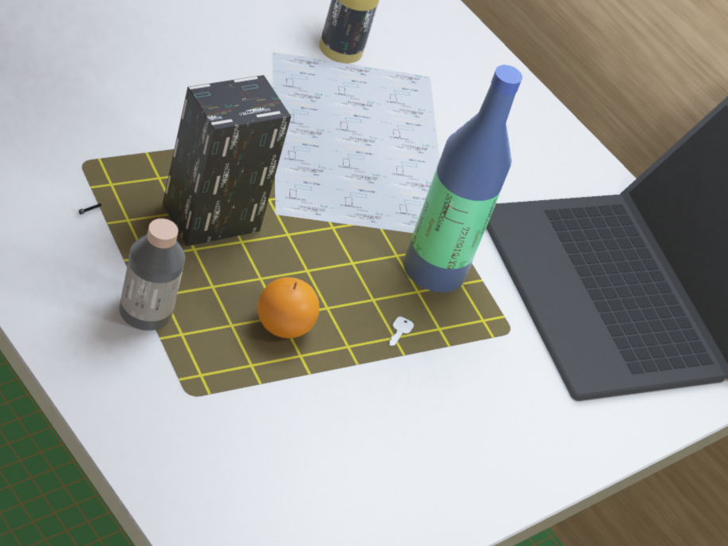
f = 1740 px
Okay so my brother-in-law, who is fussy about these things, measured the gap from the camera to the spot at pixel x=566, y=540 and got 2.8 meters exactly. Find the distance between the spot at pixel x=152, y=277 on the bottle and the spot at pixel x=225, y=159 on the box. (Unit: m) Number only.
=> 0.17
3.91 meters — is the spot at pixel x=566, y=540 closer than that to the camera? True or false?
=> true
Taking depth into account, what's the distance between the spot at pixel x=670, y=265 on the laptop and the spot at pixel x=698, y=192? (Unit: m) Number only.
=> 0.1
